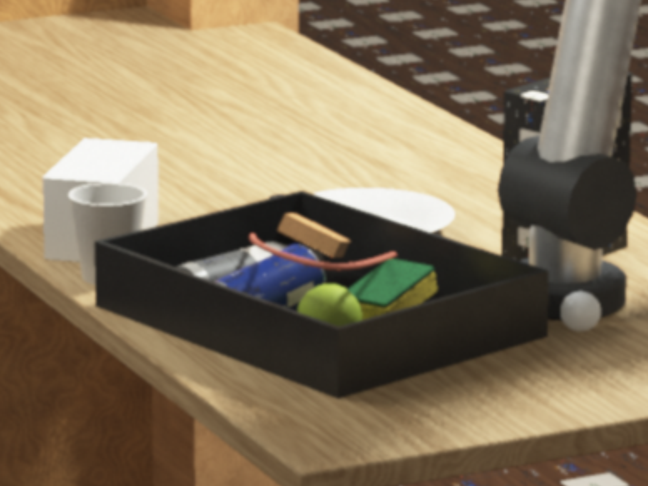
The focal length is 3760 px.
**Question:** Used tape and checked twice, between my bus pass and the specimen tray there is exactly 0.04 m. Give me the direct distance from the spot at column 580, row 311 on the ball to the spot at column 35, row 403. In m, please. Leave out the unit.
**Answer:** 1.69

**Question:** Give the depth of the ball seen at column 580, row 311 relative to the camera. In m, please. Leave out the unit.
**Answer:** 4.02

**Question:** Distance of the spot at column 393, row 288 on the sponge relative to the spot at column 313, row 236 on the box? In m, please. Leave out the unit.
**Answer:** 0.16

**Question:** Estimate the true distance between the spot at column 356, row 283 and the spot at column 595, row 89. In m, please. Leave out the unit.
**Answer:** 0.36

